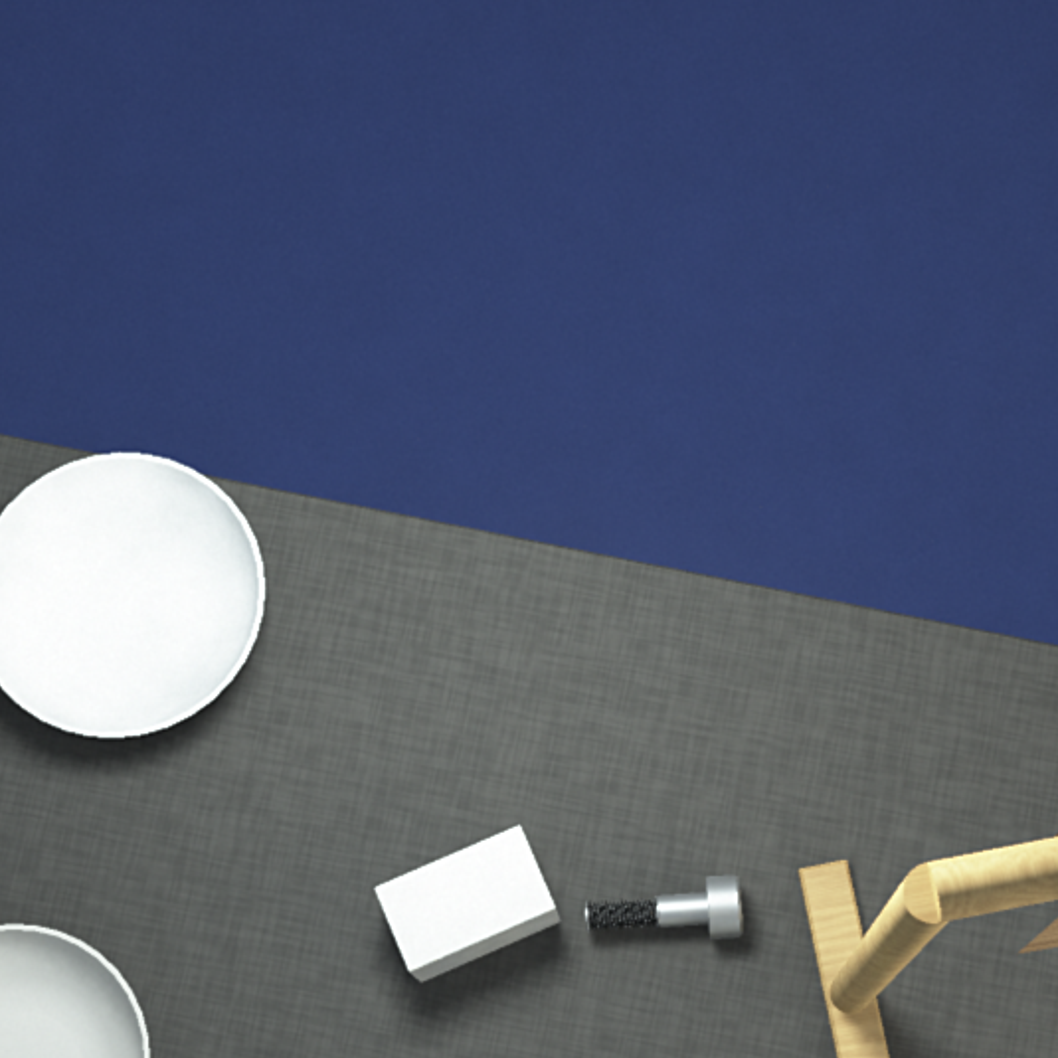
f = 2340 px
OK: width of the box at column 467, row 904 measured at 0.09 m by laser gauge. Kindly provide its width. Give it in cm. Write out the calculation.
True size ≈ 9.0 cm (your figure)
There's nothing to calculate: the width is 9.0 cm.
